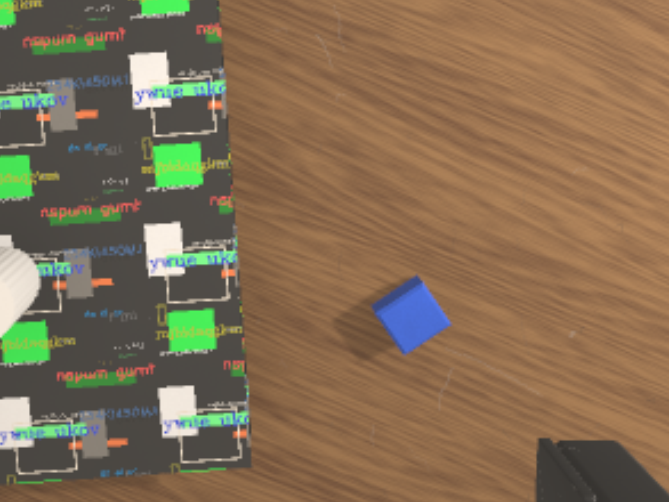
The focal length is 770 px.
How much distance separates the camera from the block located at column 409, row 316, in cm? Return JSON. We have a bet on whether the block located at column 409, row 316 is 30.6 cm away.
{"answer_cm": 30.9}
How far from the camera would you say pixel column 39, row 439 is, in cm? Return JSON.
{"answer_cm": 29.2}
